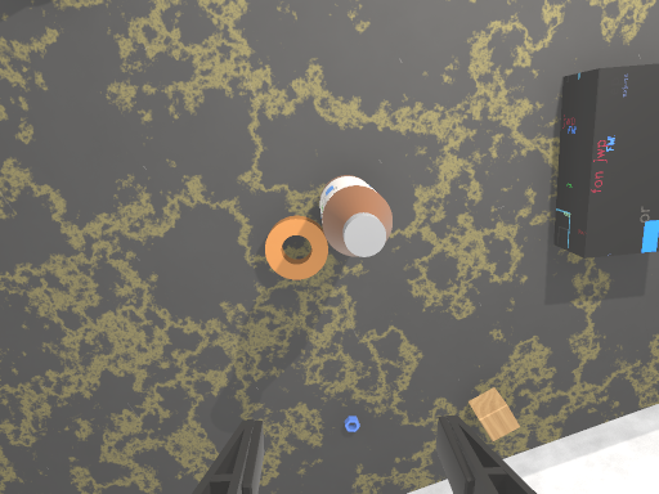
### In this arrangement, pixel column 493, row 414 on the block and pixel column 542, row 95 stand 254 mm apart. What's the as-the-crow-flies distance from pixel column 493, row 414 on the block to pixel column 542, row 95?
254 mm

